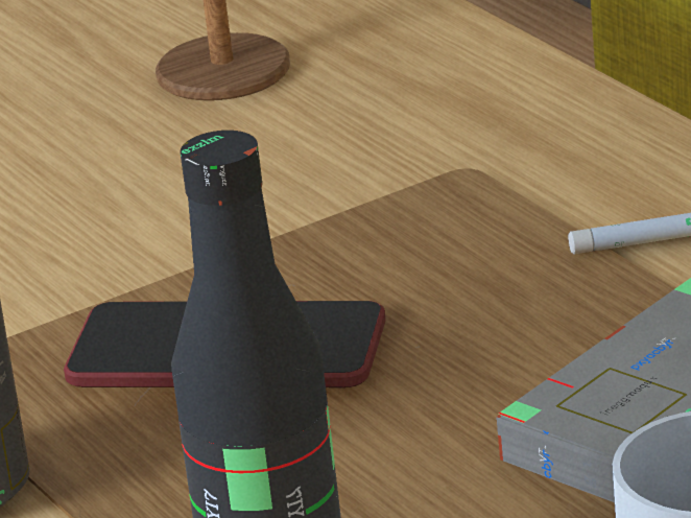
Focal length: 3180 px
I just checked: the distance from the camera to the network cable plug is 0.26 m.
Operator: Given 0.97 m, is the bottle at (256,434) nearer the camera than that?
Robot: Nope.
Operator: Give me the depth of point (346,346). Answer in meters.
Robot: 1.52
